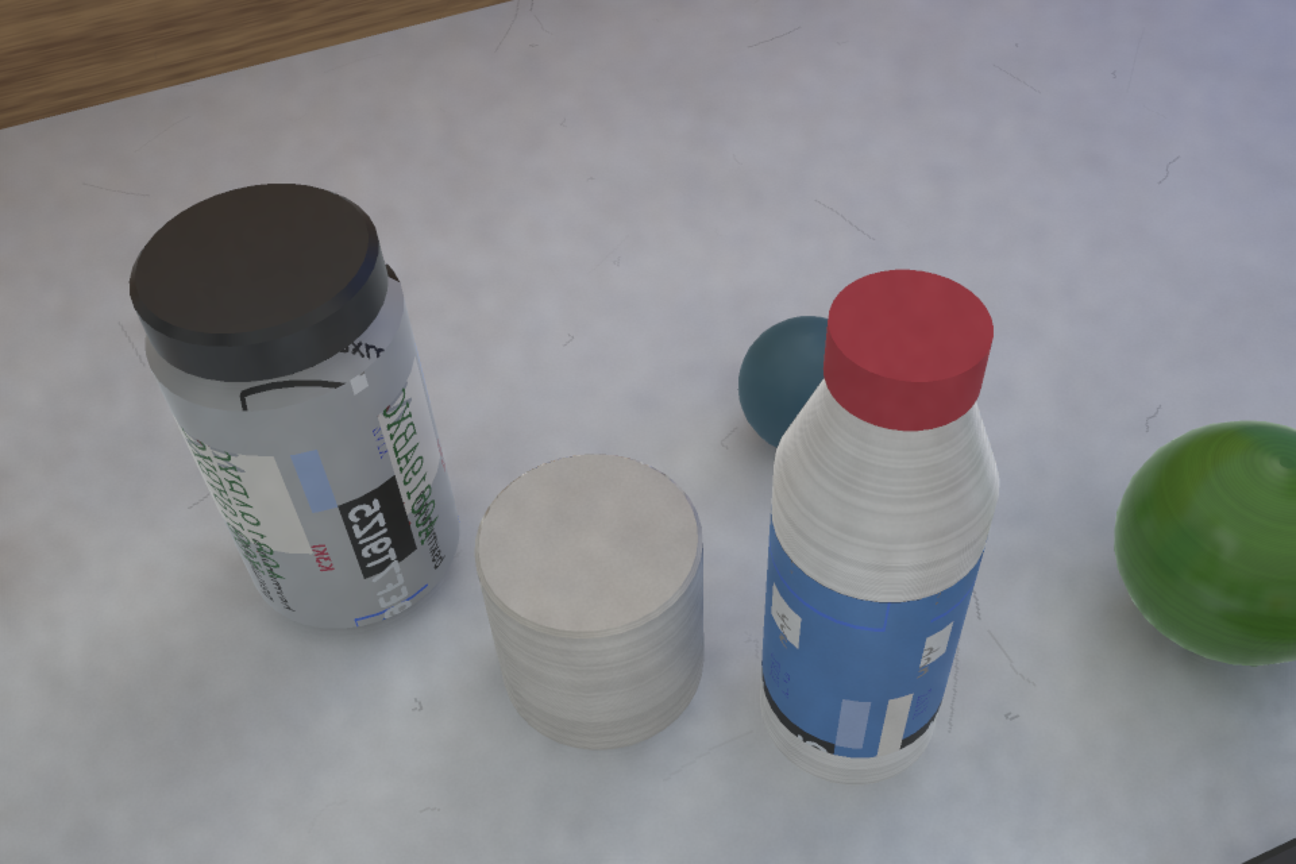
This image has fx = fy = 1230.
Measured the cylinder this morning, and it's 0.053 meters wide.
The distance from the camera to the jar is 0.281 meters.
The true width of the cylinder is 0.053 meters.
